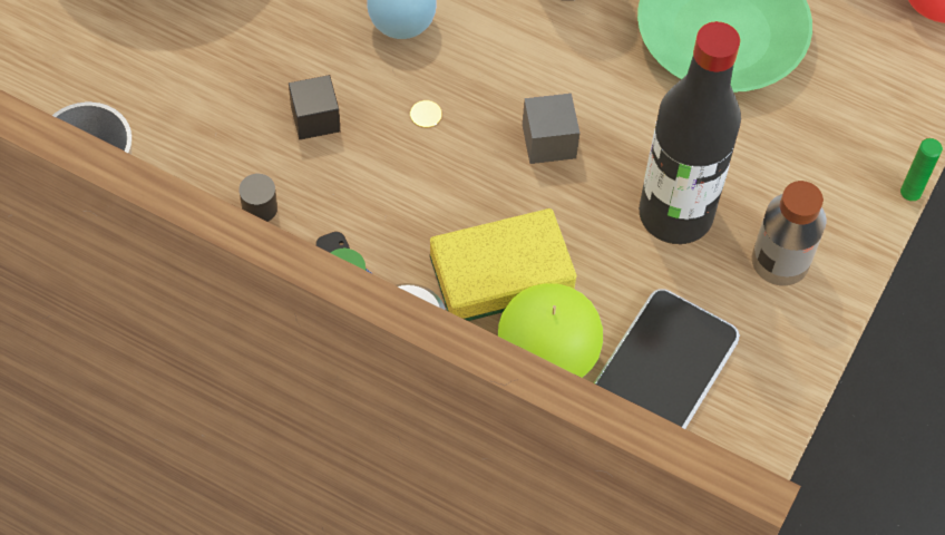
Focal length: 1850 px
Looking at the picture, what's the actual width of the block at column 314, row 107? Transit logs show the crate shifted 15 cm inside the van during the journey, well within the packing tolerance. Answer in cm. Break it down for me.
Distance from the camera ≈ 145.6 cm
Edges: (292, 111), (336, 102)
Apparent size = √((336 - 292)² + (111 - 102)²) = 45 px
Actual size = distance from the camera · apparent size / focal length = 145.6 · 45 / 1850 = 3.5 cm
